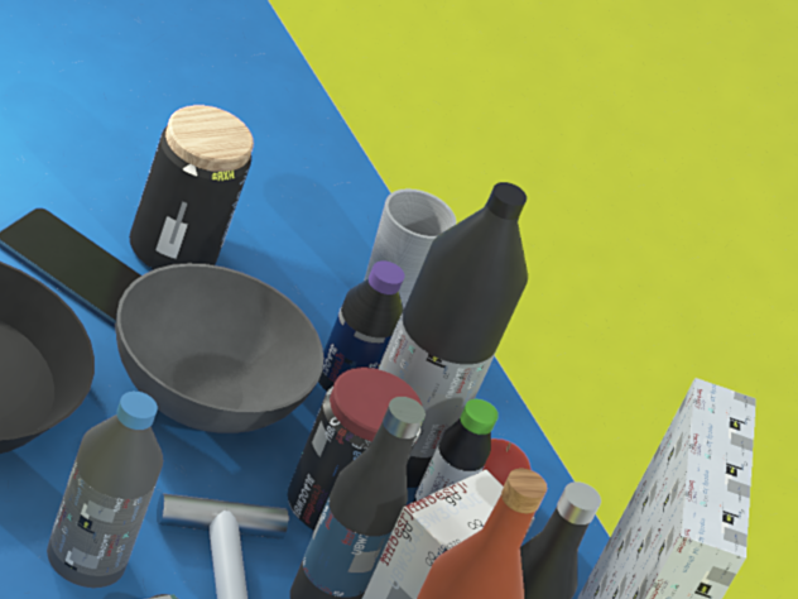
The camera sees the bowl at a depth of 8 ft.
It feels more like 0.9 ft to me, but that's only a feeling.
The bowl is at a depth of 8 ft.
